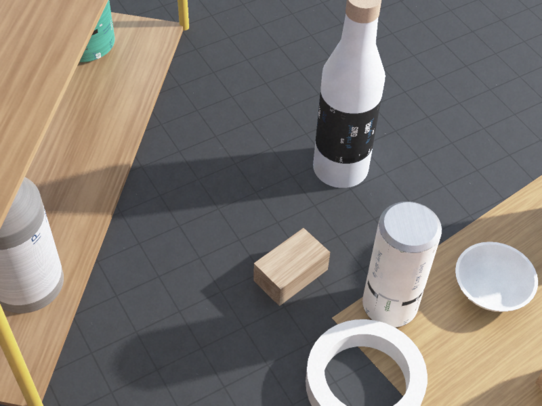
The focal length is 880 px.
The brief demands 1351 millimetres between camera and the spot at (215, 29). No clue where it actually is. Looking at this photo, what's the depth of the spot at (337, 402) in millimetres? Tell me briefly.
Approximately 759 millimetres.

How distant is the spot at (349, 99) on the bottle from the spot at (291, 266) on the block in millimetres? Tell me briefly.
It comes to 167 millimetres.

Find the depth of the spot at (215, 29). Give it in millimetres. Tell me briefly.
Roughly 1079 millimetres from the viewpoint.

